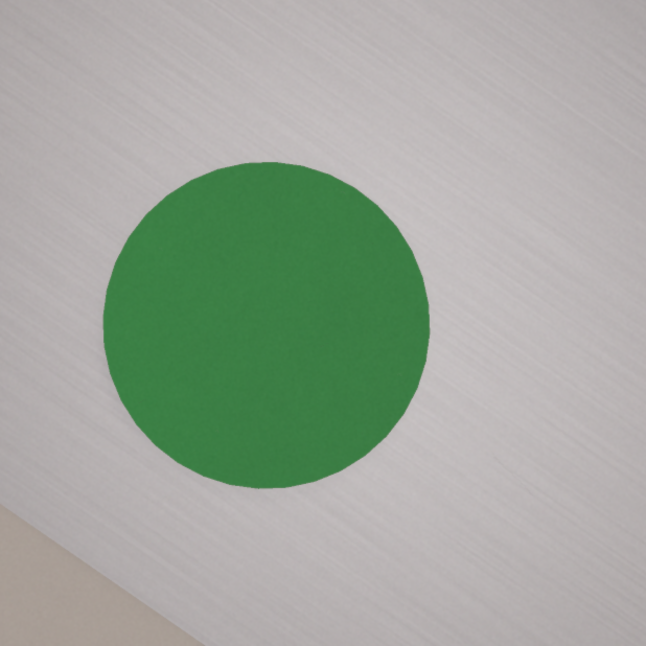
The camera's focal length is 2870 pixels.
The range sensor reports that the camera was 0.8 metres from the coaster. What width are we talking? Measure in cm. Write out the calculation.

Depth = 80.0 cm (given)
Edges: (104, 325), (429, 325)
Size in pixels = 429 - 104 = 325 px
Actual size = depth × size in pixels / focal length = 80.0 × 325 / 2870 = 9.1 cm
